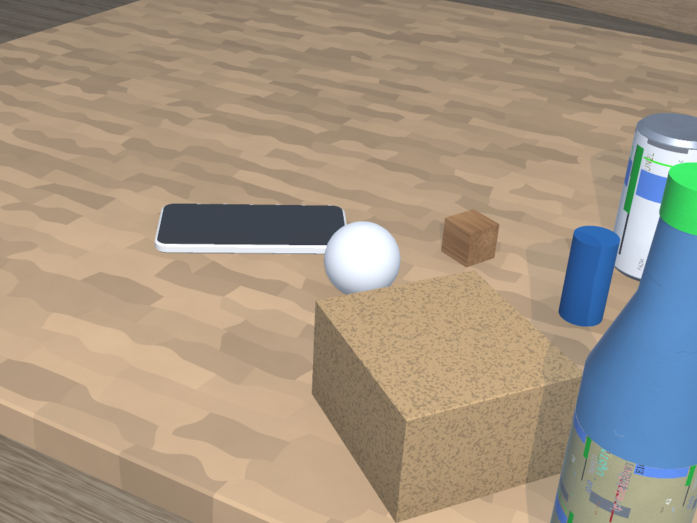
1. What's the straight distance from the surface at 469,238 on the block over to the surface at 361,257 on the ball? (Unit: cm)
around 11.3 cm
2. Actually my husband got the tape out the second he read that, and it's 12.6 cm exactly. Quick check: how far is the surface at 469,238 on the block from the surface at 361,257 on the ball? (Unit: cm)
12.6 cm
